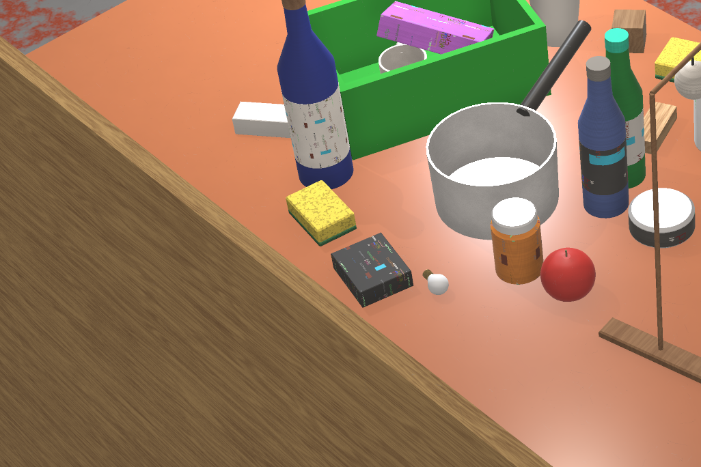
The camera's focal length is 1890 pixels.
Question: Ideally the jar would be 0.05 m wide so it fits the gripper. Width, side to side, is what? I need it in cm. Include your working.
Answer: Depth ~ 234.2 cm
Edge pixels: (492, 243), (541, 239)
Apparent size = sqrt((541 - 492)**2 + (243 - 239)**2) = 49 px
Actual size = depth * apparent size / focal length = 234.2 * 49 / 1890 = 6.1 cm
